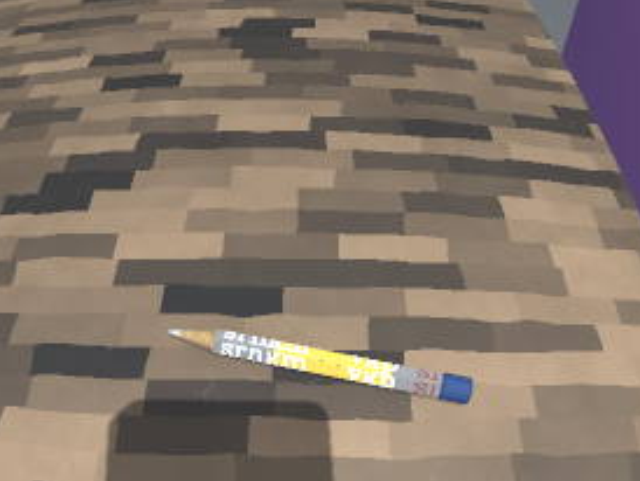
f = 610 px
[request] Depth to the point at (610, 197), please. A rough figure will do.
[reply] roughly 30 centimeters
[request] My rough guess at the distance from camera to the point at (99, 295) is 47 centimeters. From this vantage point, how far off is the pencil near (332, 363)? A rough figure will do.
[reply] roughly 21 centimeters
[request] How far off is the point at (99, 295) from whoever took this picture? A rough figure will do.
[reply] roughly 24 centimeters
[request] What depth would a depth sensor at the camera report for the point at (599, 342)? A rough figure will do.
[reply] roughly 23 centimeters
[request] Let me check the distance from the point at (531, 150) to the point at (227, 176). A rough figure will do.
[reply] roughly 16 centimeters
